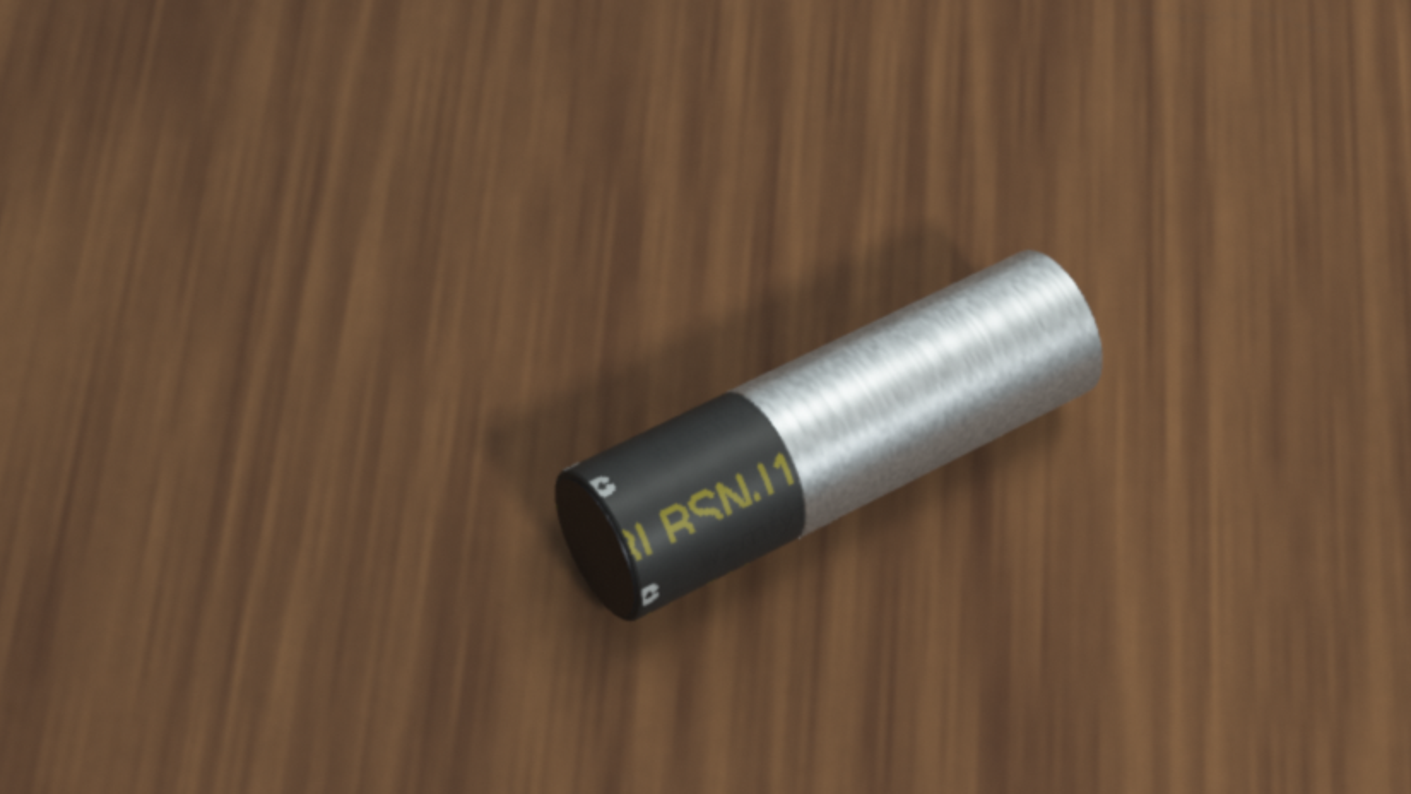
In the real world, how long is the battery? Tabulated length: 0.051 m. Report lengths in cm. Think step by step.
True span ~ 5.1 cm (from the question)
No estimate is needed, so the answer is 5.1 cm.
